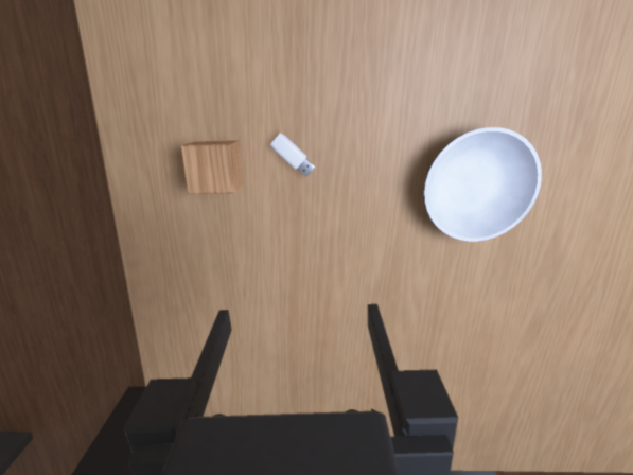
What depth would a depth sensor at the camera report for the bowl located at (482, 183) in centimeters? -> approx. 33.2 cm
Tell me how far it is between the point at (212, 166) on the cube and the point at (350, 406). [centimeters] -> approx. 33 cm
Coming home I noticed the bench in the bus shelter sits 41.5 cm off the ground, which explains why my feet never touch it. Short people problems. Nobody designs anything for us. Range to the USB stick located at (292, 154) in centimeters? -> approx. 31.4 cm
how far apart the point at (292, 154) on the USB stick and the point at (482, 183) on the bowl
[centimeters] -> approx. 18.2 cm
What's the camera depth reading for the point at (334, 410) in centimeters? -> approx. 43.3 cm
